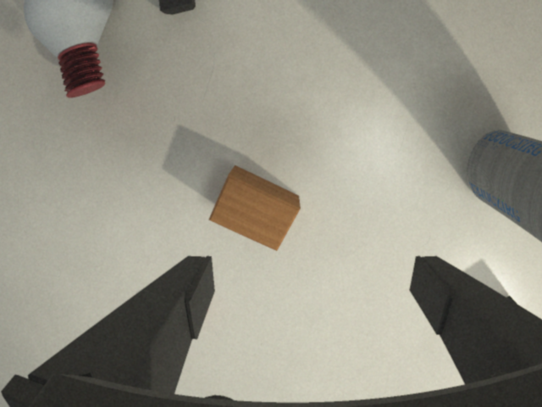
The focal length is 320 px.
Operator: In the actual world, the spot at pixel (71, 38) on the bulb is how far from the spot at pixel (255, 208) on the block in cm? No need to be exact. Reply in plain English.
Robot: The distance is about 14 centimeters.
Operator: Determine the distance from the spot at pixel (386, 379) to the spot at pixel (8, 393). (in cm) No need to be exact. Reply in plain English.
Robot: My estimate is 31 centimeters.
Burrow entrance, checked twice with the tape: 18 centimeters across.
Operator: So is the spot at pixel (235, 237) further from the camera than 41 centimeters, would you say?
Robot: no
